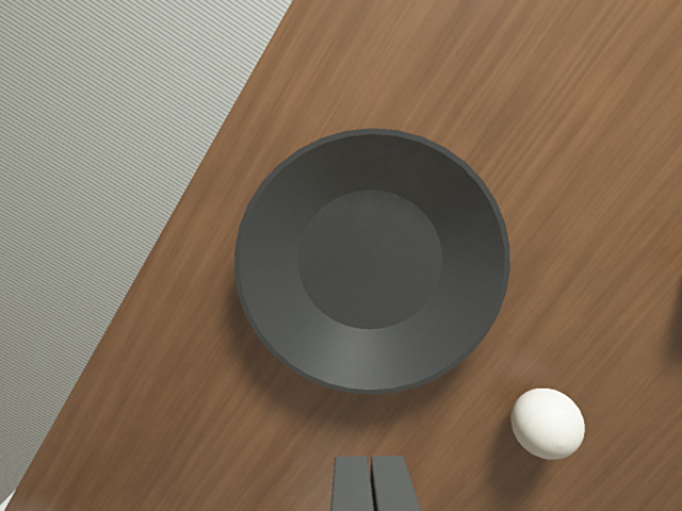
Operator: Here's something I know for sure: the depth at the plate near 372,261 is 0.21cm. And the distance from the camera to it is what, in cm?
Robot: 0.21cm can't be right. It looks like about 26.8cm.
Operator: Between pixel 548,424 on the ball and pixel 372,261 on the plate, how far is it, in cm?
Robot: 13.3cm
